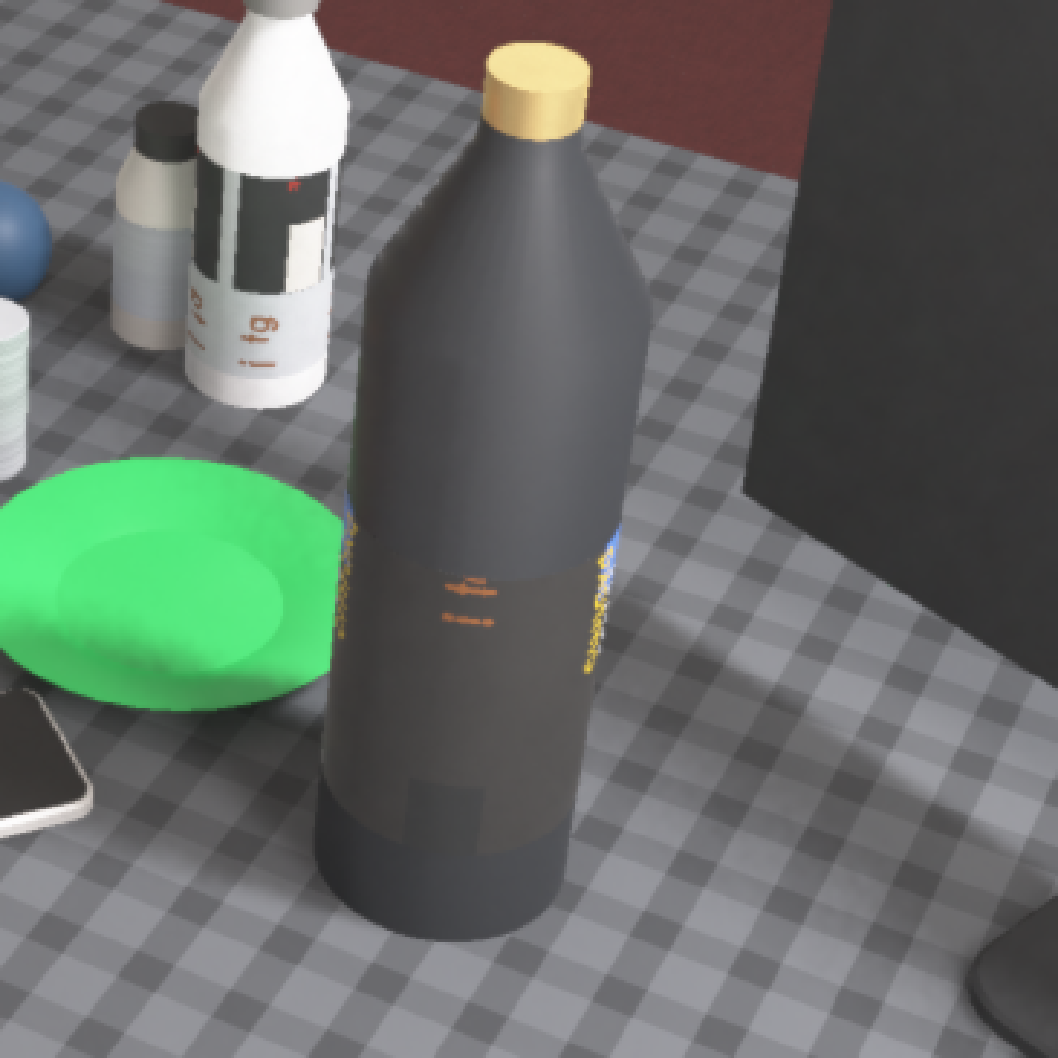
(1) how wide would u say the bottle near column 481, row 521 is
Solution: 85 millimetres.
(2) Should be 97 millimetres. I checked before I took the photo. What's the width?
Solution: 97 millimetres.
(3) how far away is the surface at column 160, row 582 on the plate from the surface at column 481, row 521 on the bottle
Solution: 306 millimetres.
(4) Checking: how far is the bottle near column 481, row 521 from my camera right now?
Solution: 1061 millimetres.
